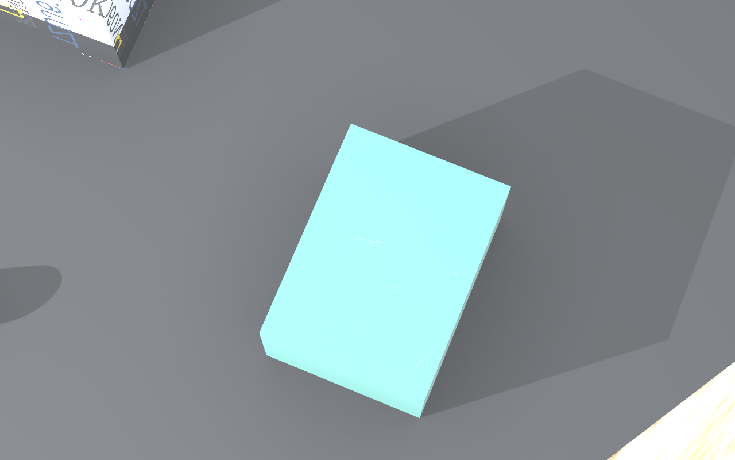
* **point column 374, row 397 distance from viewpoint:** 0.444 m
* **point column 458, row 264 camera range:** 0.424 m
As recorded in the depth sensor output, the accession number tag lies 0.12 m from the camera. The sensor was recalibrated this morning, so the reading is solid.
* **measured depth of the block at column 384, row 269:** 0.424 m
